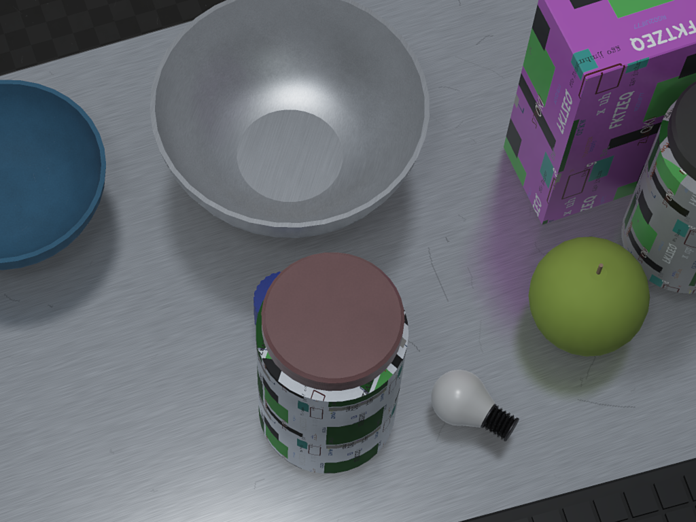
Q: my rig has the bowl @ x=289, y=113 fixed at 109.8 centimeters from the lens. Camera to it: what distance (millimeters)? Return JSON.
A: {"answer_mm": 1098}
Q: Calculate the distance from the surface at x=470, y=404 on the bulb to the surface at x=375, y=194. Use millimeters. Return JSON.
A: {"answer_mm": 151}
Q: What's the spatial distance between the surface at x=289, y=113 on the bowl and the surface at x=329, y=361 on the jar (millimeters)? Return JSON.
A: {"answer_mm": 273}
